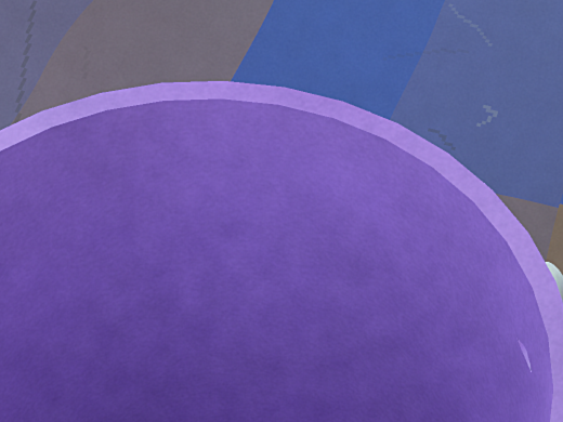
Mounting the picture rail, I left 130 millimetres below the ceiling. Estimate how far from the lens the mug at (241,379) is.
360 millimetres
